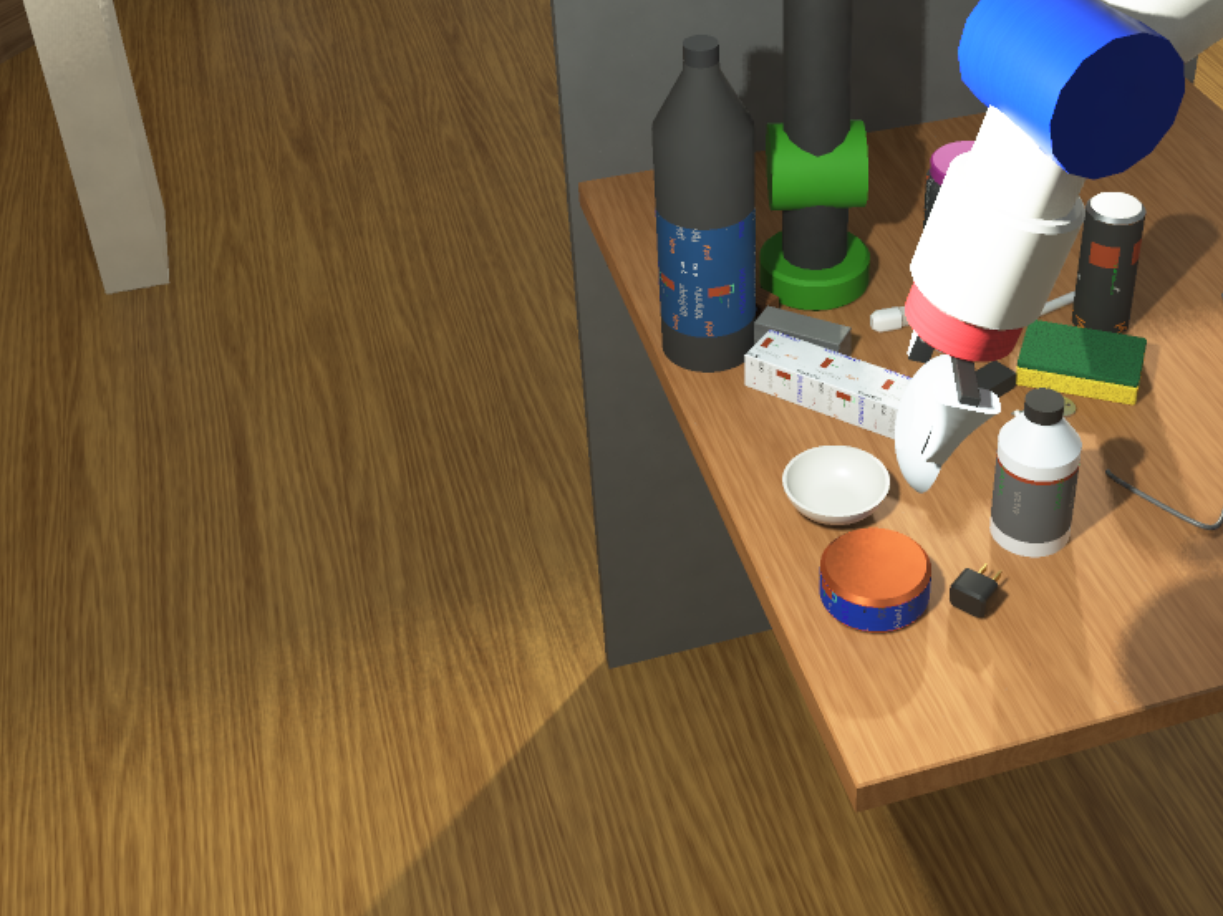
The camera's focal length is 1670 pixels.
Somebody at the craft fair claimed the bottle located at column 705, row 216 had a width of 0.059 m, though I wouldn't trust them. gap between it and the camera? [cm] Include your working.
True span ≈ 8.6 cm
Edges: (655, 205), (755, 202)
Apparent span = √((755 − 655)² + (205 − 202)²) = 100 px
Depth = focal length × true span / apparent span = 1670 × 8.6 / 100 = 143.6 cm
